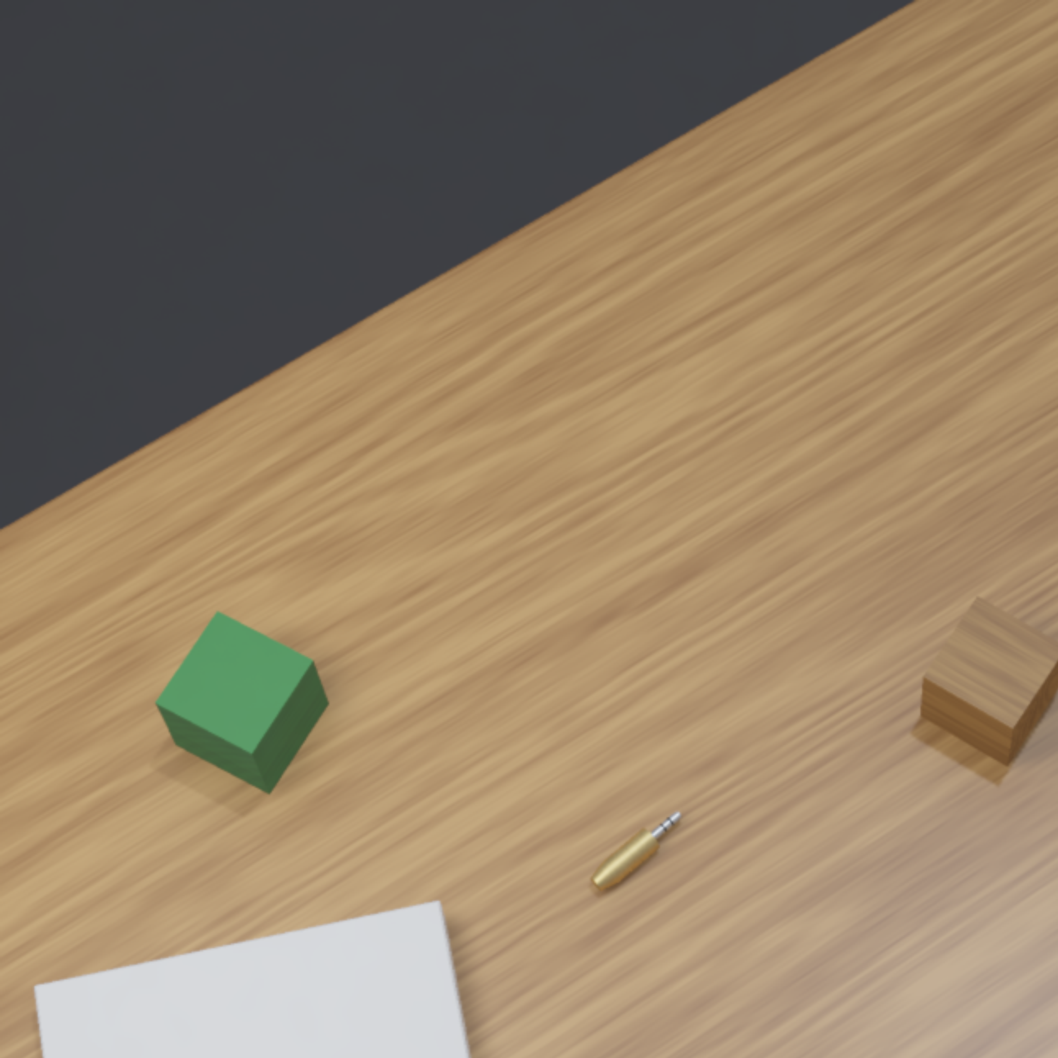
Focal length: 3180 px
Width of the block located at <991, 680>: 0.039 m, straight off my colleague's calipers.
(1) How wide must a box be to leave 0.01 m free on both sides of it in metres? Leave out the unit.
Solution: 0.059
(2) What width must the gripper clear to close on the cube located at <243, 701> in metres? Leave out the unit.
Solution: 0.049
